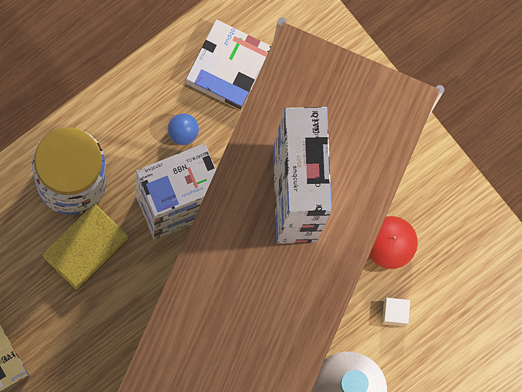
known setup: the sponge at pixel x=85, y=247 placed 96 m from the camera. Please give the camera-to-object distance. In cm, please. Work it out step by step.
96 m can't be right, so I'll go by the picture.
True span ~ 6.2 cm
Edges: (67, 229), (103, 264)
Span in pixels = sqrt((103 - 67)**2 + (264 - 229)**2) = 50 px
Focal length ~ 2180 px
Distance from the camera = focal length * true span / span in pixels = 2180 * 6.2 / 50 = 270.3 cm
